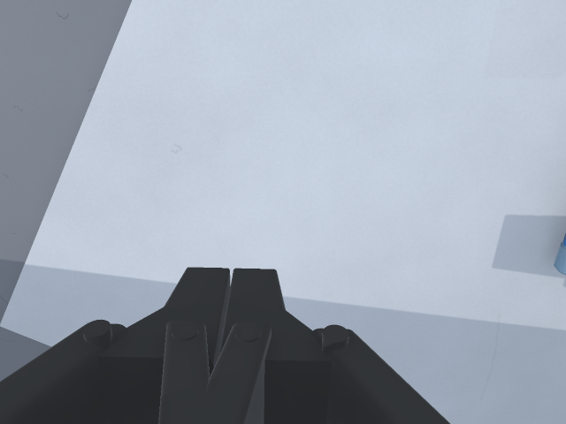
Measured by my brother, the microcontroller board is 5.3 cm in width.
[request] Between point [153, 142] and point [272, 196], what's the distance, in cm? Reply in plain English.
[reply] The distance is about 4.1cm.
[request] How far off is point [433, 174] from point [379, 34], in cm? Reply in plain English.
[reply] About 4.7cm.
